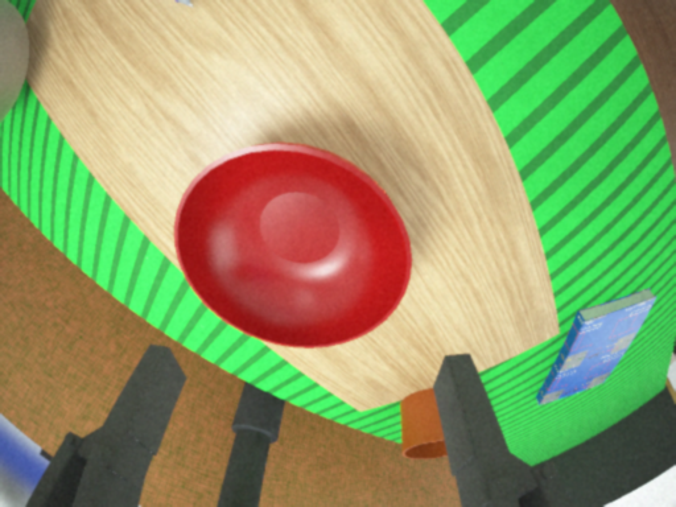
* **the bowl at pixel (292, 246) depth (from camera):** 235 mm
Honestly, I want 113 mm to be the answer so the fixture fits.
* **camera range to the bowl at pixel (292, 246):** 235 mm
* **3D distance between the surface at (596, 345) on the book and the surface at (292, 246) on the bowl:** 401 mm
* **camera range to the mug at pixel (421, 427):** 310 mm
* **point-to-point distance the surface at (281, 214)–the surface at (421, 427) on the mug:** 299 mm
